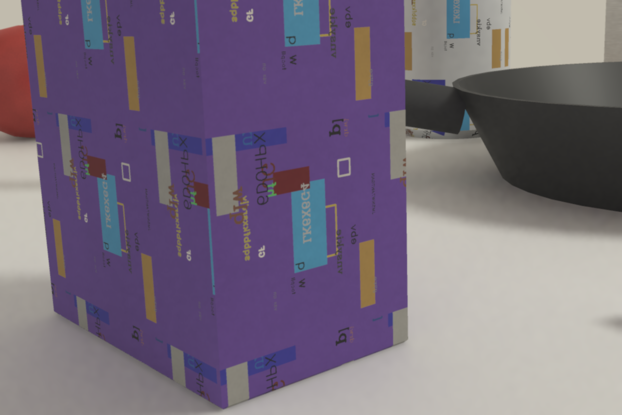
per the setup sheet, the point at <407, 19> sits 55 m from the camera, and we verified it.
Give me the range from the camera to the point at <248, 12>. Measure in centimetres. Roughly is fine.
The point at <248, 12> sits about 18 centimeters away.

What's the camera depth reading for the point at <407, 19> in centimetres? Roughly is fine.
That 55 m doesn't fit this picture. I'd estimate 55 centimeters.

